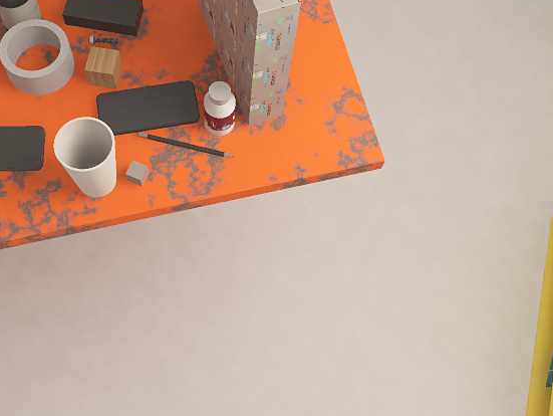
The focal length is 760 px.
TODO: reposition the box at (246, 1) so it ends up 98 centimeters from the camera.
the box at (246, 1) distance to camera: 88 centimeters
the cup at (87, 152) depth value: 102 centimeters
